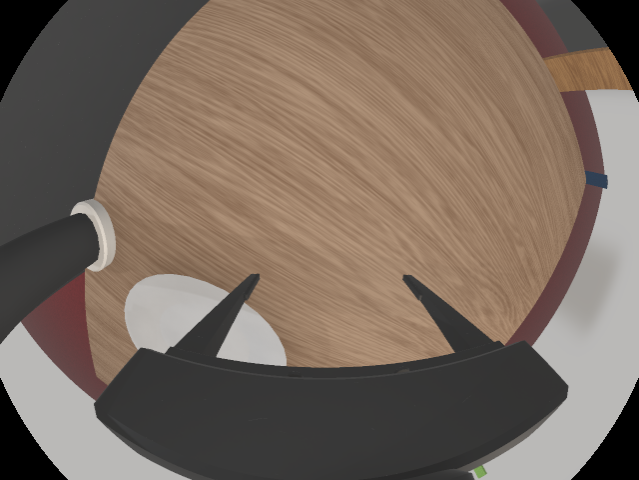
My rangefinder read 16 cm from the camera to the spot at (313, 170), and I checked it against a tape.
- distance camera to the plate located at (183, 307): 17.9 cm.
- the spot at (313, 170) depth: 16 cm.
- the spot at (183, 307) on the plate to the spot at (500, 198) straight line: 36.8 cm.
